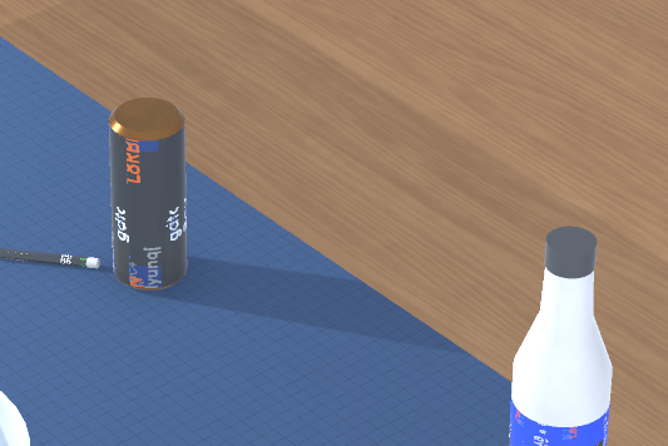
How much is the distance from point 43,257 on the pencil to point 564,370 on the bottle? 0.49 meters.
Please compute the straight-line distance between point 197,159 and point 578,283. 2.01 meters.
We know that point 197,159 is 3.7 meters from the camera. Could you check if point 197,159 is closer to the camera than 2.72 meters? No.
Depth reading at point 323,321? 2.06 meters.
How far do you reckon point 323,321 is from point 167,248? 0.12 meters.
